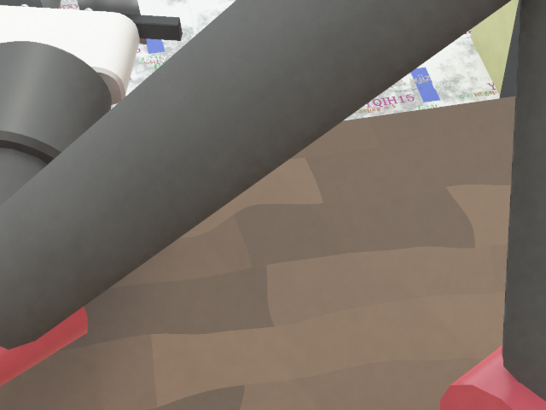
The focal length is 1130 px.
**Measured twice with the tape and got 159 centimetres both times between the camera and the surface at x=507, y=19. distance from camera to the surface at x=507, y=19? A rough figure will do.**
159 centimetres

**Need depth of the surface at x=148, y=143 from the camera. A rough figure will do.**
~30 centimetres

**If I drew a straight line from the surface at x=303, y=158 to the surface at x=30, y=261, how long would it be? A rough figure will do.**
~24 centimetres

